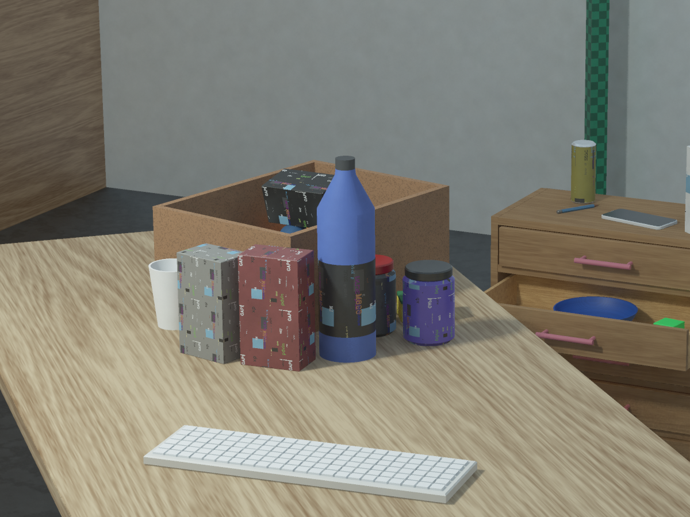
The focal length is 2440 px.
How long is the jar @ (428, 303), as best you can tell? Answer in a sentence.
It's about 14 cm long.
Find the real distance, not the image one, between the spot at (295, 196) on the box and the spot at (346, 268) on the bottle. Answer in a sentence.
My estimate is 37 cm.
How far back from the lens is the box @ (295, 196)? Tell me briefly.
Roughly 402 cm.
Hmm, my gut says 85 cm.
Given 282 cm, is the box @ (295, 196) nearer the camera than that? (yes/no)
no
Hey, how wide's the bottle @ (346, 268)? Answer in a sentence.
My estimate is 9 cm.
